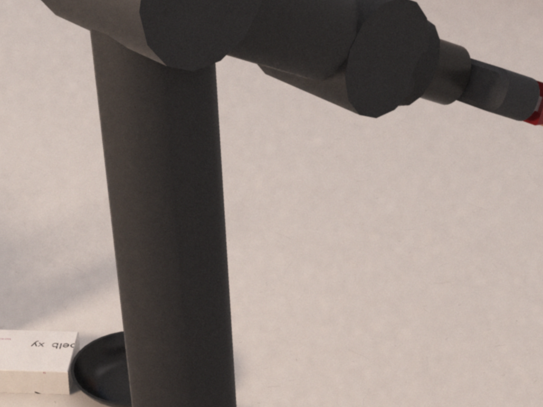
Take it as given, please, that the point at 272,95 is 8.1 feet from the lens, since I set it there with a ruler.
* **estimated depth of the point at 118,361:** 5.8 feet.
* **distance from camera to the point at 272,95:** 8.1 feet.
